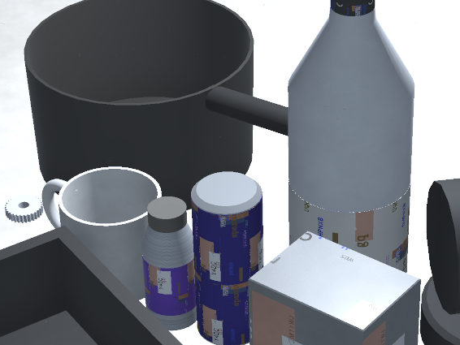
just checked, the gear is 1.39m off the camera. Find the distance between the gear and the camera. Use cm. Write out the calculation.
Depth = 139.0 cm, as given
No estimate is needed, so the answer is 139.0 cm.
